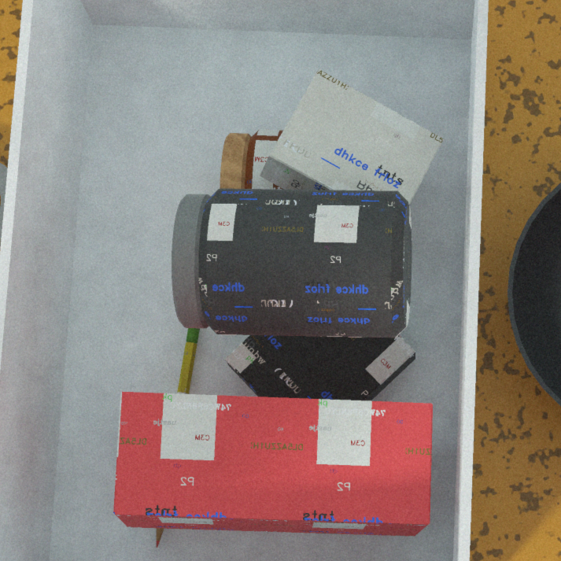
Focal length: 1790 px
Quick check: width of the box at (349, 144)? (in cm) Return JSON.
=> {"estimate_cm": 8.4}
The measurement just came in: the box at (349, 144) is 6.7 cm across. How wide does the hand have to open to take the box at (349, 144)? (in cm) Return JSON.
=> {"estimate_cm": 6.7}
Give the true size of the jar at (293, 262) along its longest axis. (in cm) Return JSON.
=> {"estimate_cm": 10.4}
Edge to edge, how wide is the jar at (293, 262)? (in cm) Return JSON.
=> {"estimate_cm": 6.4}
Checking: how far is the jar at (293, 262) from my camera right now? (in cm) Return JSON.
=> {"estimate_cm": 76.8}
